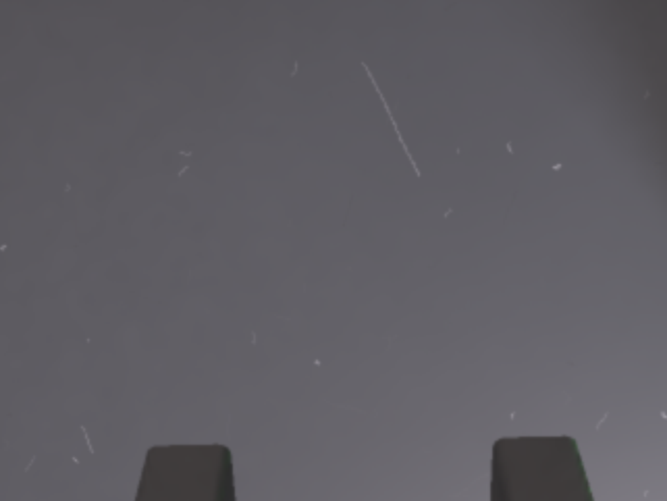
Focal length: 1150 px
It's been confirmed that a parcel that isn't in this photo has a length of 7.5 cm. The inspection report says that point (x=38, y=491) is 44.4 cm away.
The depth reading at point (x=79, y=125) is 45.6 cm.
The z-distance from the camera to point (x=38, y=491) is 44.4 cm.
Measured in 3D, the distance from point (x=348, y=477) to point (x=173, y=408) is 7.3 cm.
